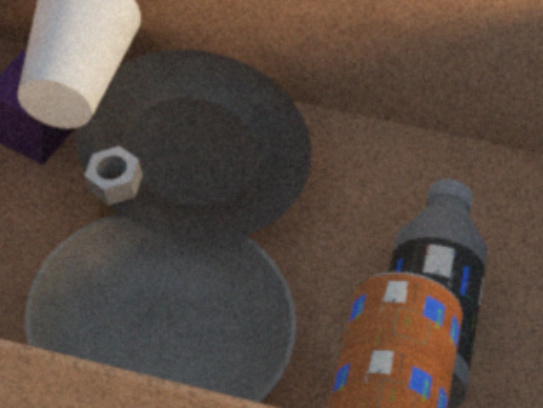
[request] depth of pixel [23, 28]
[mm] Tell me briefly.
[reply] The camera sees pixel [23, 28] at a depth of 1124 millimeters.
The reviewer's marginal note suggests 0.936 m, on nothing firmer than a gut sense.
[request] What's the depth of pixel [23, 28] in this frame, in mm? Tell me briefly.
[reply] Pixel [23, 28] sits 1124 millimeters from the camera.
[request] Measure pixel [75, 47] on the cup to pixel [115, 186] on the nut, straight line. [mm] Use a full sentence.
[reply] The distance from pixel [75, 47] on the cup to pixel [115, 186] on the nut is 98 millimeters.
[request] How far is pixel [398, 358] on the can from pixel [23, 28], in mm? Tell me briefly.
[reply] Pixel [398, 358] on the can and pixel [23, 28] are 450 millimeters apart.
